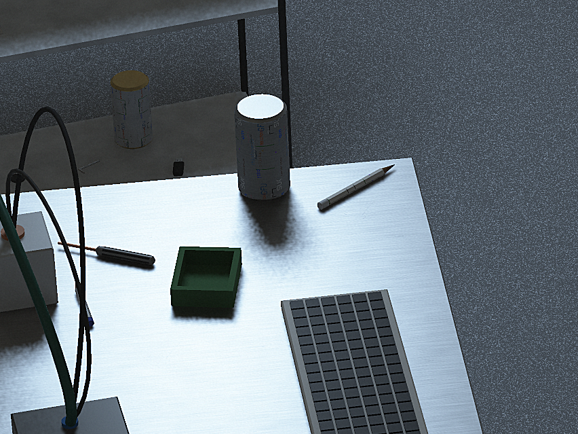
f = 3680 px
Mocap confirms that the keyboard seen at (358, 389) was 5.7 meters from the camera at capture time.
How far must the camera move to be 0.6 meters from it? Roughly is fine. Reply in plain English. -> Going by the figure you gave, it's 5.1 meters.
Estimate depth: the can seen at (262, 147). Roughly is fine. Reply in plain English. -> The depth of the can seen at (262, 147) is 6.1 meters.
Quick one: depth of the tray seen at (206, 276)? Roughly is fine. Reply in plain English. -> The tray seen at (206, 276) has a depth from the camera of 6 meters.
